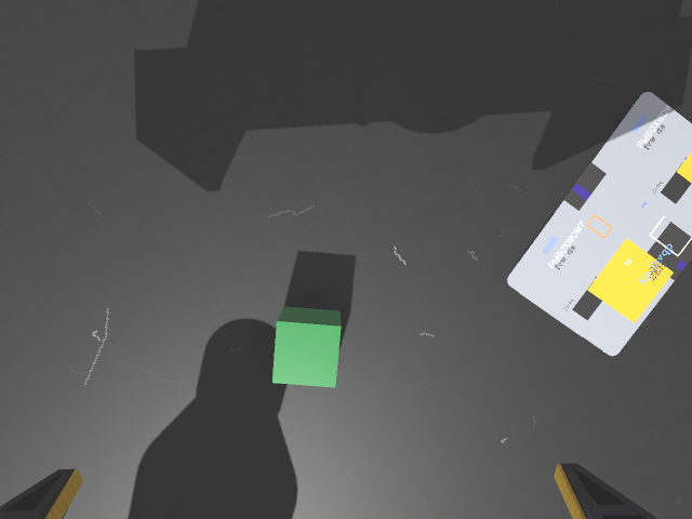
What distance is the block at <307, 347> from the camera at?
149 mm from the camera.

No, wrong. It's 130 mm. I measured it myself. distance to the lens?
It's 130 mm.

